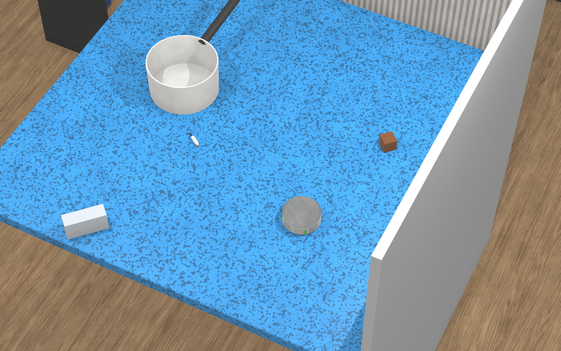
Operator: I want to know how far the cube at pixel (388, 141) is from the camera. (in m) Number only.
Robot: 2.75
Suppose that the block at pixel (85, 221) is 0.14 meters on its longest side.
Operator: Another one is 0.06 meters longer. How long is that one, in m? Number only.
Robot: 0.2
